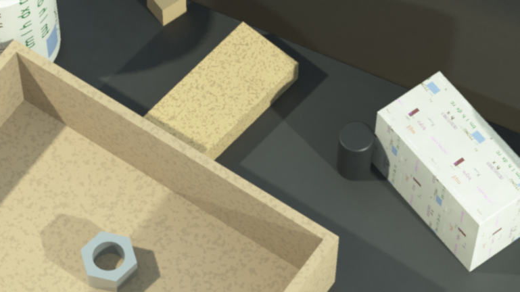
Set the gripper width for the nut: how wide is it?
0.04 m

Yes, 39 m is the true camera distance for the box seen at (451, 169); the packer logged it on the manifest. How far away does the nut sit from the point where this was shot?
1.7 m

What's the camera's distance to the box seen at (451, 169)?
About 1.65 m, going by the photo. Is 39 m a typo?

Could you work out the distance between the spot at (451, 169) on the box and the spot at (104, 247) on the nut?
0.27 m

